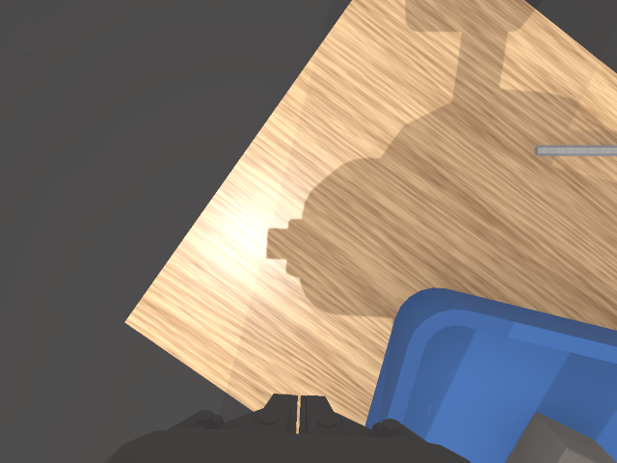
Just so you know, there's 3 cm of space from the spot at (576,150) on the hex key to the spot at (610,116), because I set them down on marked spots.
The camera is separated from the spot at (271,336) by 32 cm.
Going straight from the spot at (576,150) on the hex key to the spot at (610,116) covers 3 cm.
